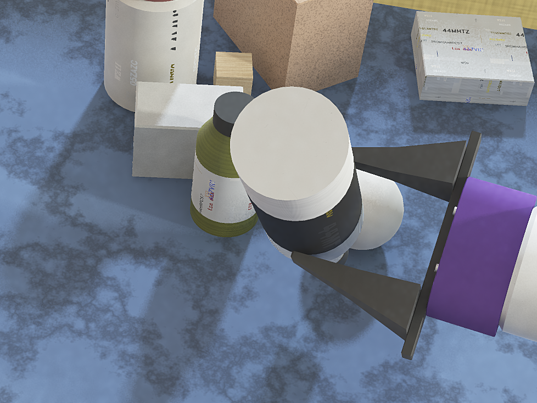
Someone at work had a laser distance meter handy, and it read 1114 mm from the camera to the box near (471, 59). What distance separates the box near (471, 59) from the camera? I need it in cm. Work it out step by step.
Distance = 111.4 cm (your figure)
No estimate is needed, so the answer is 111.4 cm.
